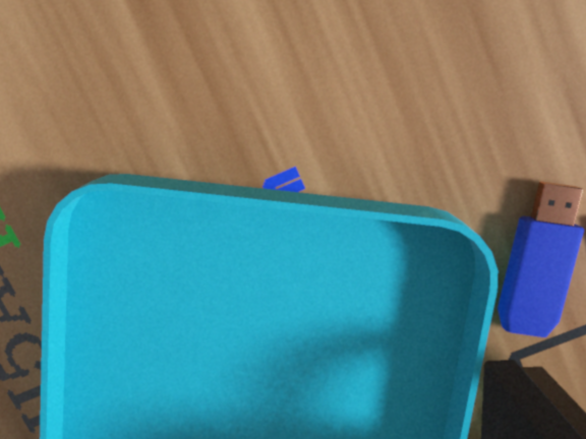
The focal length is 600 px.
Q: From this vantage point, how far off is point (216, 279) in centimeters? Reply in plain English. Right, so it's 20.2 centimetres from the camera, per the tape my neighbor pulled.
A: 20.2 centimetres, going by the figure you gave.
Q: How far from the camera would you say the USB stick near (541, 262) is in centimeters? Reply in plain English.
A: The depth is 19.6 centimetres.
